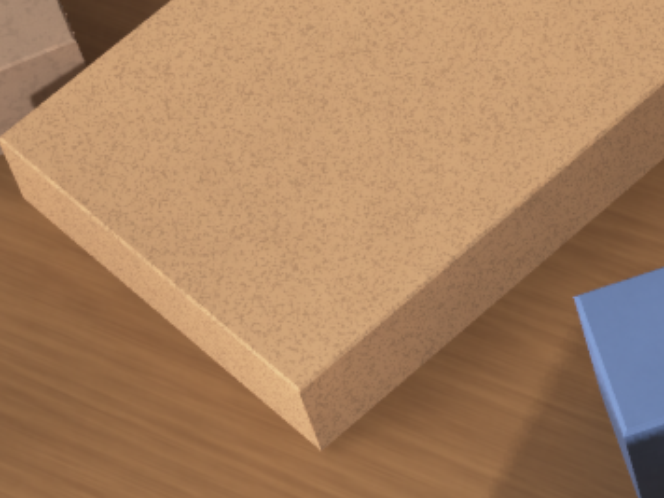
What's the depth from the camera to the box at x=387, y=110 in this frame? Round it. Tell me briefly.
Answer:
The depth of the box at x=387, y=110 is 116 centimeters.
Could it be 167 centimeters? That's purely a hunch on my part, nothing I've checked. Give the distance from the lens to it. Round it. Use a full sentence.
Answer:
The camera sees the box at x=387, y=110 at a depth of 116 centimeters.
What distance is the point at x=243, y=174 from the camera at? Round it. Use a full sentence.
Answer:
Measured from the camera, the point at x=243, y=174 is 116 centimeters away.
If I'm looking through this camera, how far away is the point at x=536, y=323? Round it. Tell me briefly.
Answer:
The scene depth at the point at x=536, y=323 is 114 centimeters.
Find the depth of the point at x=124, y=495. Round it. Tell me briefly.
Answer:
The depth of the point at x=124, y=495 is 114 centimeters.
